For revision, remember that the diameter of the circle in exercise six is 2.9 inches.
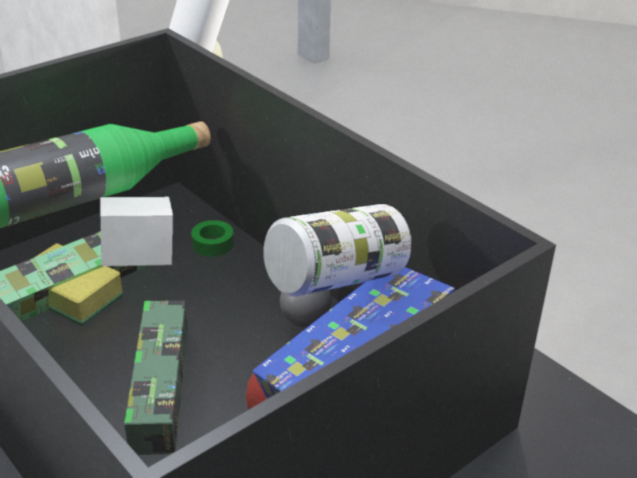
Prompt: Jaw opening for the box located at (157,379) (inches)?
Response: 1.9

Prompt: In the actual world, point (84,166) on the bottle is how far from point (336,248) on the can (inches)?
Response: 13.7

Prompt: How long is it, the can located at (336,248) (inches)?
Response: 5.2

